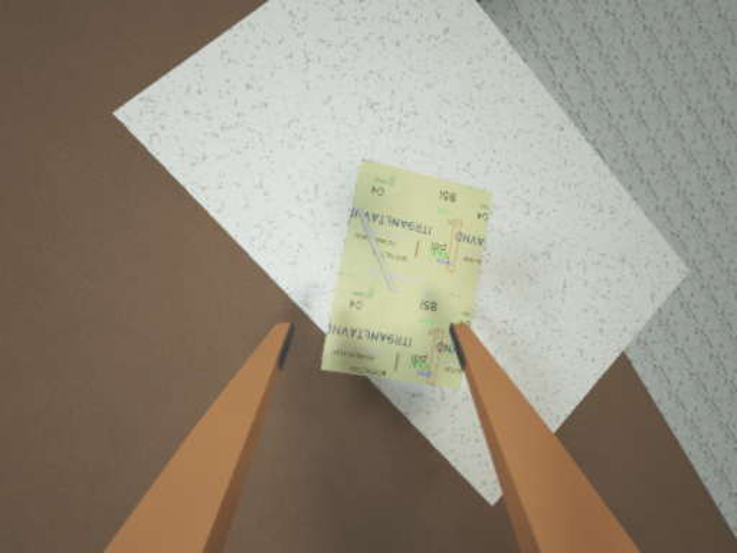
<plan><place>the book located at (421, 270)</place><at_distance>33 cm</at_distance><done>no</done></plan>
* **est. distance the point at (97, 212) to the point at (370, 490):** 36 cm.
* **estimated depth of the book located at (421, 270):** 25 cm.
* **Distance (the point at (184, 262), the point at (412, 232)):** 21 cm.
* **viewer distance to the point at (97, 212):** 24 cm.
